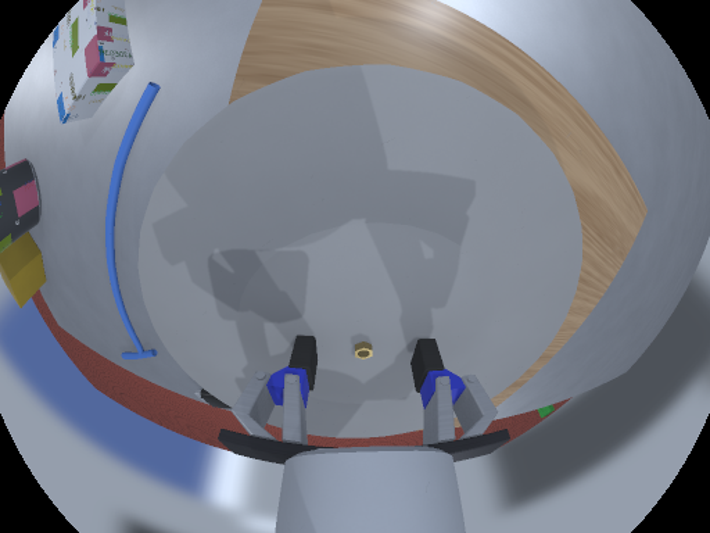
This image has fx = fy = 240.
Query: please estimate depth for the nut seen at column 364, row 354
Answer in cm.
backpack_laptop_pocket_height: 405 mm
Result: about 13.1 cm
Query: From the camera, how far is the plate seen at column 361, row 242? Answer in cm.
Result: about 9.6 cm
